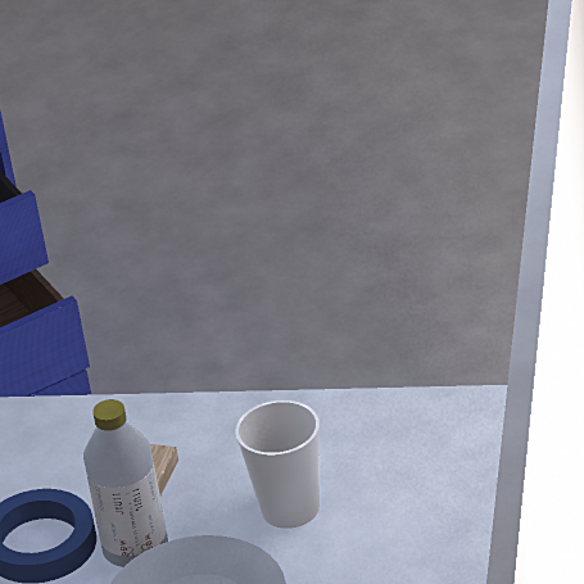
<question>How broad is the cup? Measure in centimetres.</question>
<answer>7cm</answer>
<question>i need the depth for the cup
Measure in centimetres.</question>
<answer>370cm</answer>
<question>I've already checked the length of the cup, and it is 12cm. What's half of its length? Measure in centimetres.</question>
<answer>6cm</answer>
